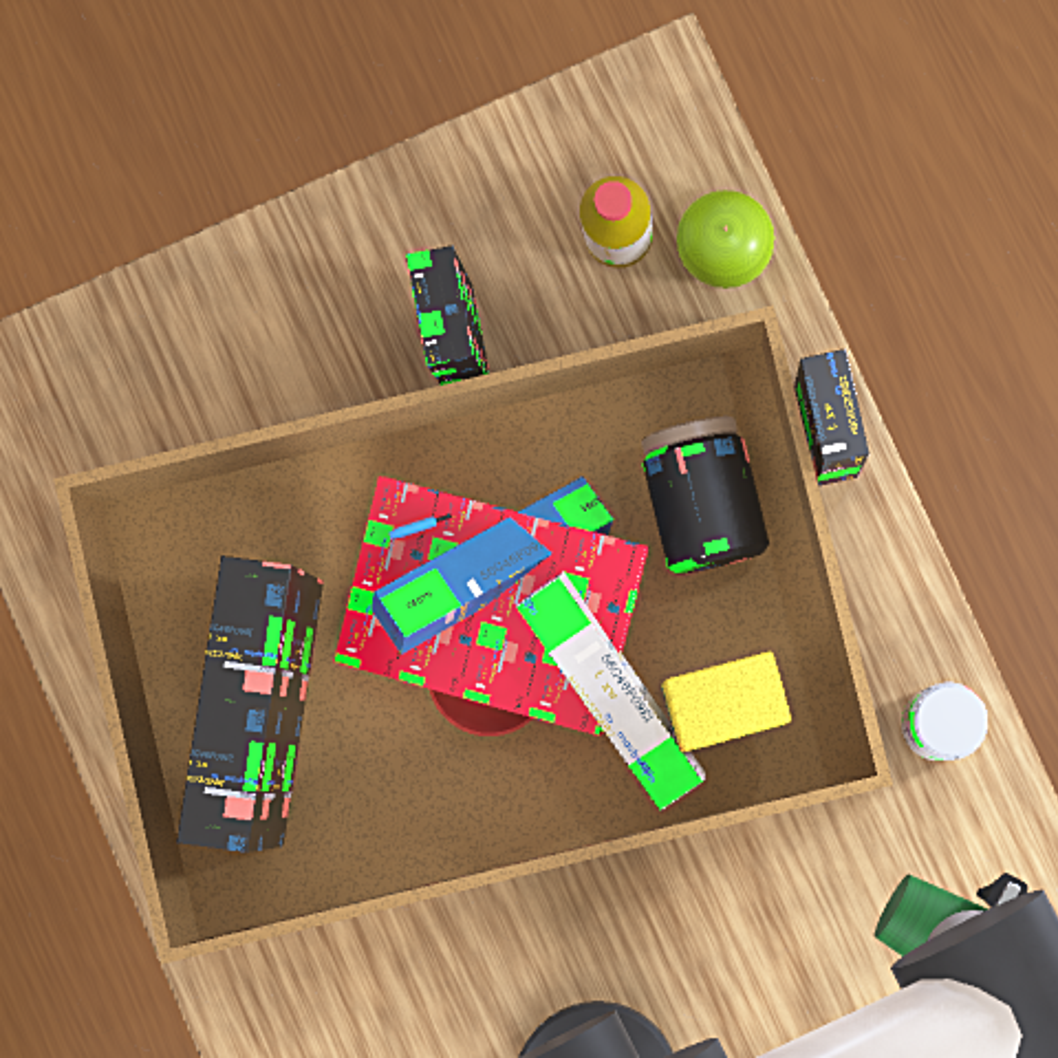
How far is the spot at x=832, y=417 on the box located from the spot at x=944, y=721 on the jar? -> Roughly 0.9 ft.
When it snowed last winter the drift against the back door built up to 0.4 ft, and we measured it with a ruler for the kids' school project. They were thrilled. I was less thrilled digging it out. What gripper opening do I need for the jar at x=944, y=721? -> Roughly 0.2 ft.
